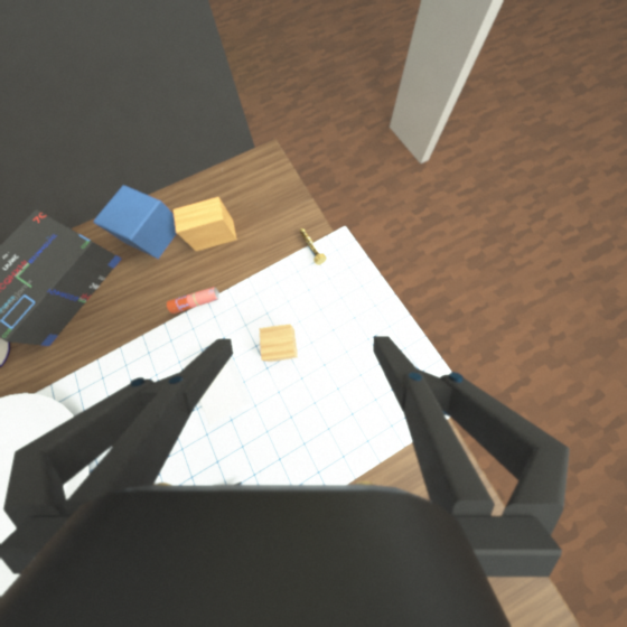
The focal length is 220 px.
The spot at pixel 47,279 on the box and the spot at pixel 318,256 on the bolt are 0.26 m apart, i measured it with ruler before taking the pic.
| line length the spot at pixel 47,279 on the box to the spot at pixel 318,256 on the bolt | 0.26 m. |
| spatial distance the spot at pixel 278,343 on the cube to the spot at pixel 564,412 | 1.316 m. |
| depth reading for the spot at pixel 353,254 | 0.237 m. |
